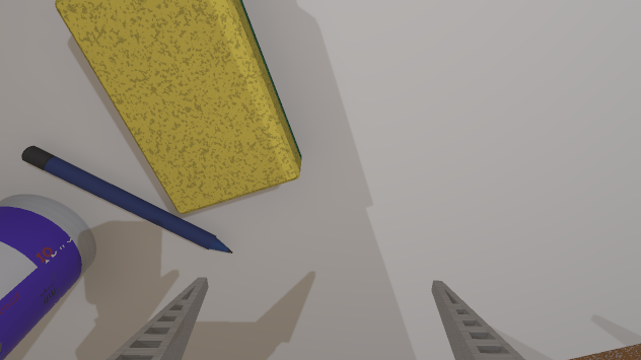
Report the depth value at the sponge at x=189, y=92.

Roughly 0.148 m.

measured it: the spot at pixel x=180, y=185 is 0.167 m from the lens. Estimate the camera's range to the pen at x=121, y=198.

Roughly 0.189 m.

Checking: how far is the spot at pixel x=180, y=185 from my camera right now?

0.167 m.

